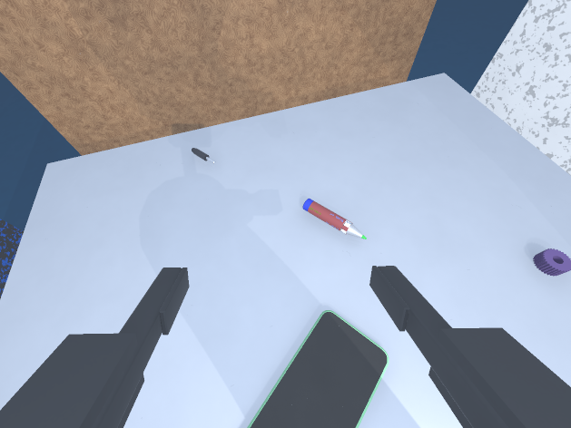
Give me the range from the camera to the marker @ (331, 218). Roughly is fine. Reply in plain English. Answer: The depth is 32 cm.
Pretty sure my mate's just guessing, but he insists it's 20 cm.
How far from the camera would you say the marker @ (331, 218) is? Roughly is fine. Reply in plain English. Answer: It's roughly 32 cm from the lens.
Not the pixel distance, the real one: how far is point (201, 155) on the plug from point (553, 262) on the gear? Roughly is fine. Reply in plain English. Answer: I get 44 cm.
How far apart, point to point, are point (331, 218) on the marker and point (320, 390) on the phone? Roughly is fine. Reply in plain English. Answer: 17 cm or so.
